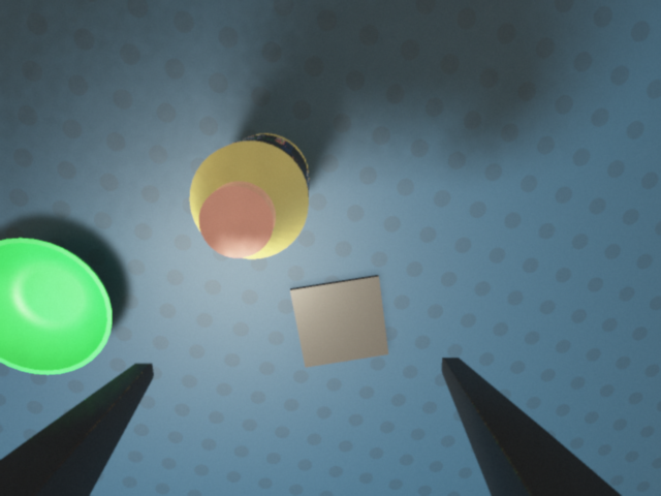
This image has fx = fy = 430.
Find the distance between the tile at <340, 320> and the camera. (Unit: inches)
13.1 in

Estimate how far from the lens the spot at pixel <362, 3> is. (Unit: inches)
10.7 in

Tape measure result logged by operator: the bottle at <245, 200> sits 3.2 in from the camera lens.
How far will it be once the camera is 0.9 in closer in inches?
2.3 in

